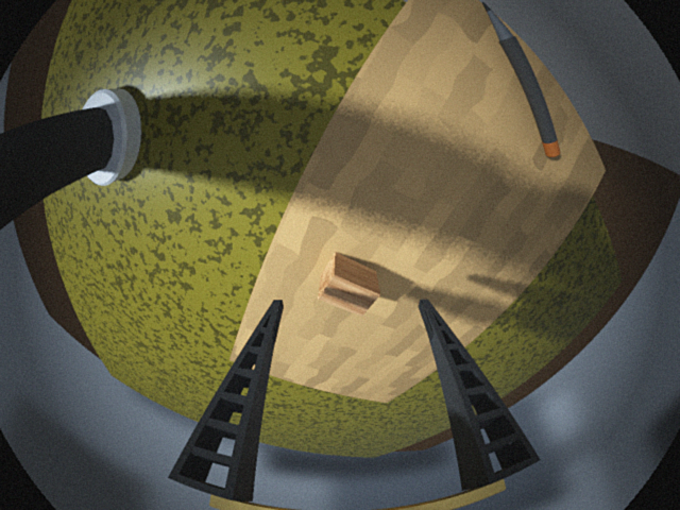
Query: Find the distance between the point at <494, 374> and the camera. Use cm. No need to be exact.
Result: 32 centimeters
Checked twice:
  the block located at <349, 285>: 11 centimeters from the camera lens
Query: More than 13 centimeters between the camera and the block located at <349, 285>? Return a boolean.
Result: false
